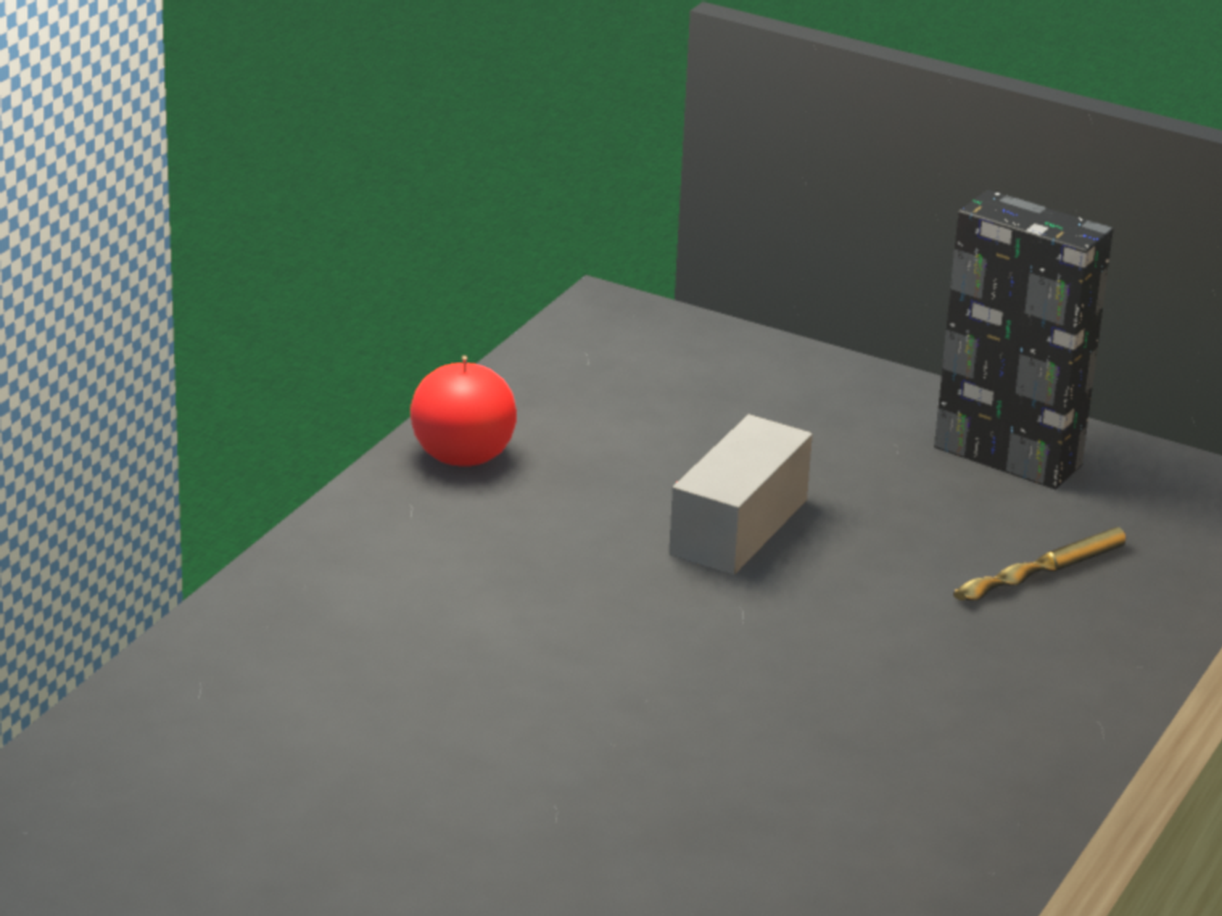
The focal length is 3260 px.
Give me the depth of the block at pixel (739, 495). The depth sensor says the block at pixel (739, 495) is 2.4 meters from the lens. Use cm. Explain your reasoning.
Distance from the camera ≈ 240.0 cm (your figure)
So the depth is 240.0 cm.
